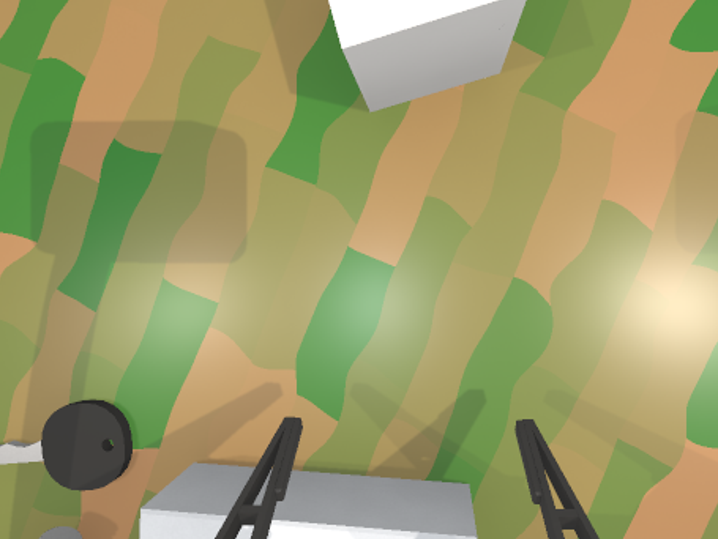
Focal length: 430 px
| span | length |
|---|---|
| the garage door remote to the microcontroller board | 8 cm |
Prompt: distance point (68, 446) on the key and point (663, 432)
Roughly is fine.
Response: Roughly 19 cm

